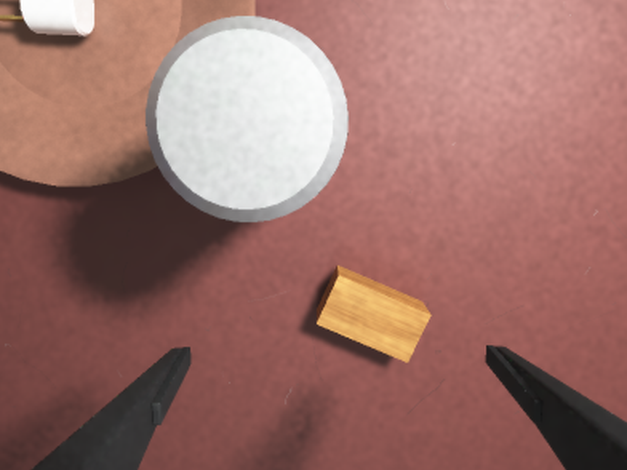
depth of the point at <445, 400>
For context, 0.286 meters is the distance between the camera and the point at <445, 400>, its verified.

0.286 meters

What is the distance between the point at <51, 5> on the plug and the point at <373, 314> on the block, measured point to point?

0.205 meters

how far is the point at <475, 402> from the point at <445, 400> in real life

0.017 meters

